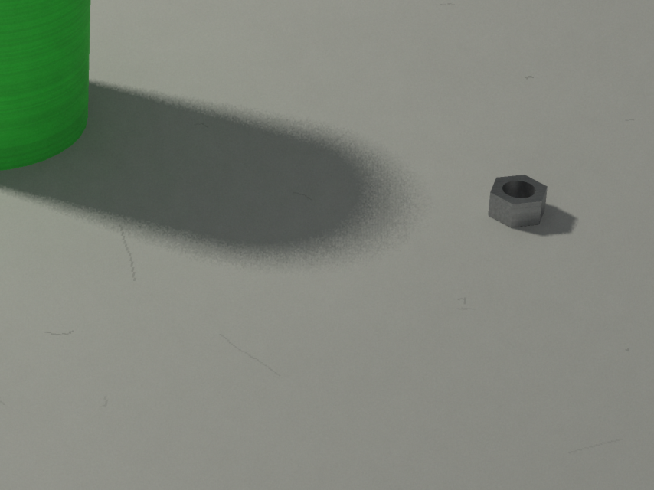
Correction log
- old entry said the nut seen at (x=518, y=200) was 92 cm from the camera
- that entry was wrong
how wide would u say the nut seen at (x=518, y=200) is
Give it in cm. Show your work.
Depth: about 119.5 cm
Edge pixels: (489, 198), (544, 203)
Apparent size = sqrt((544 - 489)^2 + (203 - 198)^2) = 55 px
Focal length: about 3280 px
Actual size = depth * apparent size / focal length = 119.5 * 55 / 3280 = 2.0 cm
